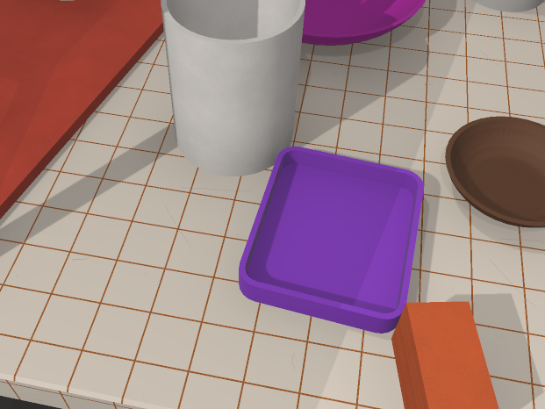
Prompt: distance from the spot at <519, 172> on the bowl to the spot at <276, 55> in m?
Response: 0.173 m

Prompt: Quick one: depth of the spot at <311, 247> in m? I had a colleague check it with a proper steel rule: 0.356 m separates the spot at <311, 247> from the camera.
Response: 0.356 m

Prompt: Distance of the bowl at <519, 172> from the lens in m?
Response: 0.396 m

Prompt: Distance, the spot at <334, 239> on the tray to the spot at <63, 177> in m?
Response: 0.168 m

